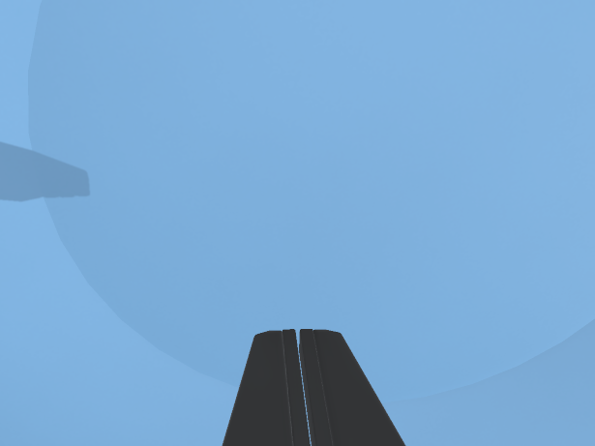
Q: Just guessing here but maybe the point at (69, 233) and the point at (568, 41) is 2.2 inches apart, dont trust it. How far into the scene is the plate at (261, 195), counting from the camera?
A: The plate at (261, 195) has a depth from the camera of 4.8 inches.
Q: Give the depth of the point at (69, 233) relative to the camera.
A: Relative to the camera, the point at (69, 233) sits at a depth of 4.8 inches.
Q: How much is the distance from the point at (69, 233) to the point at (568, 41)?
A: A straight line from the point at (69, 233) to the point at (568, 41) would be 4.1 inches long.
